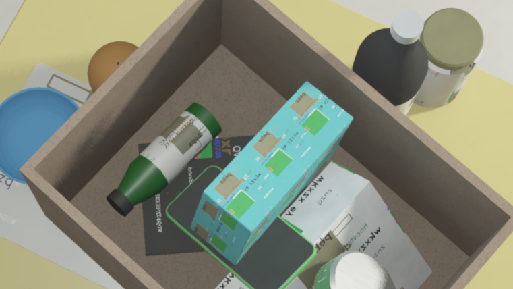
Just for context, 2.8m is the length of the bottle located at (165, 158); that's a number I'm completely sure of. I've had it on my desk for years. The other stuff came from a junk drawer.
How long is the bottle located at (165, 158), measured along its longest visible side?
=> It looks closer to 0.15m, so I'd double-check that 2.8m.
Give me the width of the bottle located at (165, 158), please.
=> 0.04m.
